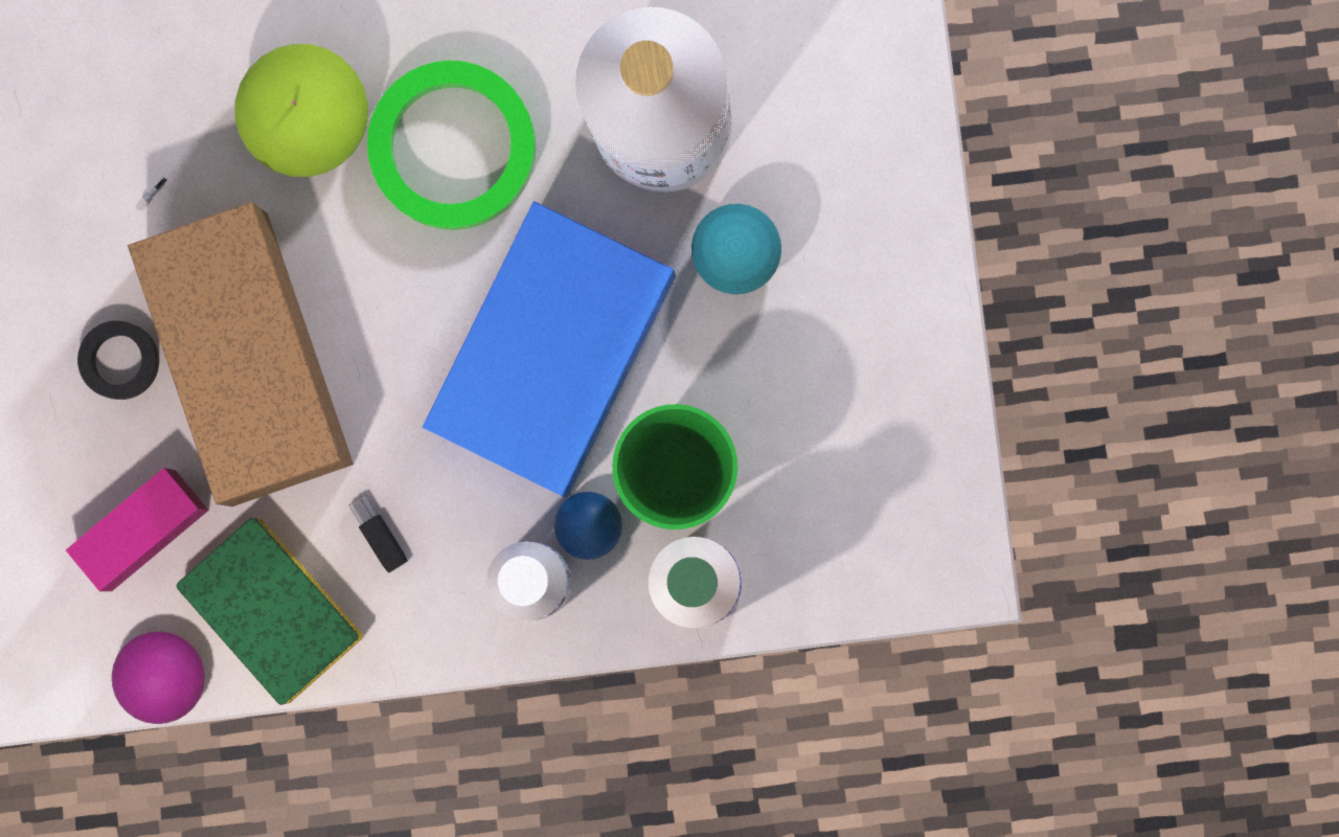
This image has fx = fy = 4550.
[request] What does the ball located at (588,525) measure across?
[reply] Approximately 0.04m.
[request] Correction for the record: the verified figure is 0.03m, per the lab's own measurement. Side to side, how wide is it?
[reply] Based on your figure, 0.03m.
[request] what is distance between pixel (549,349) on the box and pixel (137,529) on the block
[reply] 0.2m
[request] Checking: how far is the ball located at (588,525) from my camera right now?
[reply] The depth is 2.03m.
